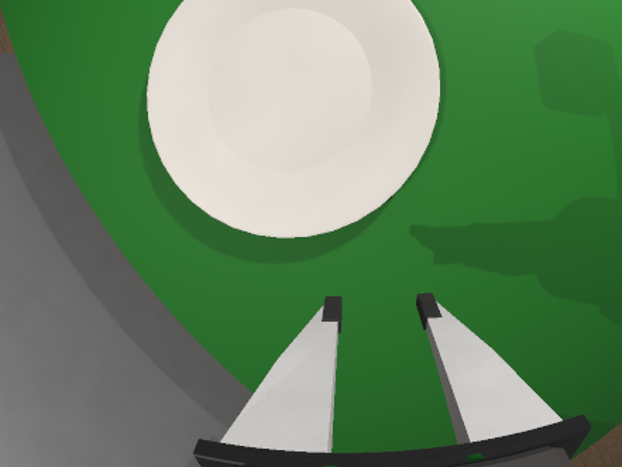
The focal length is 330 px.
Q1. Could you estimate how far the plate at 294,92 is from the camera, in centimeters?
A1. About 24.5 cm.

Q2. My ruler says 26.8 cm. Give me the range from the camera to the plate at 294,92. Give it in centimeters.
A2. The camera is 26.8 cm from the plate at 294,92.

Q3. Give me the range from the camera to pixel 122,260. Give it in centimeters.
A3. 65.4 cm from the camera.

